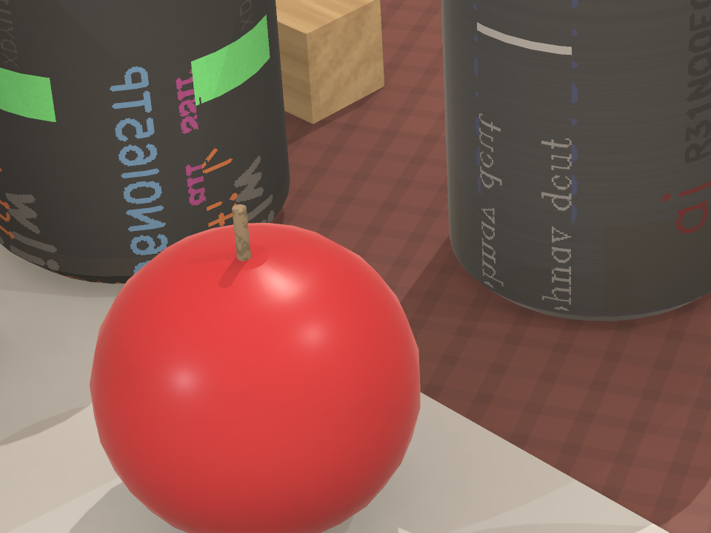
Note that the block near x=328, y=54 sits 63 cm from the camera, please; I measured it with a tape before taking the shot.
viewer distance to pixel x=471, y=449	50.5 cm
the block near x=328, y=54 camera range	63 cm
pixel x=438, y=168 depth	61.2 cm
